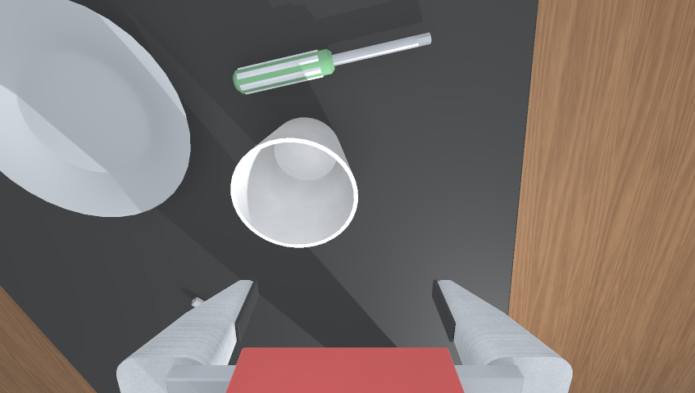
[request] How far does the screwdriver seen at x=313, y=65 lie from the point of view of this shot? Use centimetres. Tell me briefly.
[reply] The depth of the screwdriver seen at x=313, y=65 is 26.6 cm.
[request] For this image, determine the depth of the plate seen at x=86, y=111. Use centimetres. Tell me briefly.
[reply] The z-distance from the camera to the plate seen at x=86, y=111 is 29.8 cm.
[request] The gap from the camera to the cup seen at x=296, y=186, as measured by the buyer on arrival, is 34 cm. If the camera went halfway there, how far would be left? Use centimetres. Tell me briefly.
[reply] It works out to 17 cm.
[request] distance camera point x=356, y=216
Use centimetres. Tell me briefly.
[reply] The distance between the lens and point x=356, y=216 is 37.7 cm.
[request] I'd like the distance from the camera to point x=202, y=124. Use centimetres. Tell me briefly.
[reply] Point x=202, y=124 is at a depth of 32.4 cm.
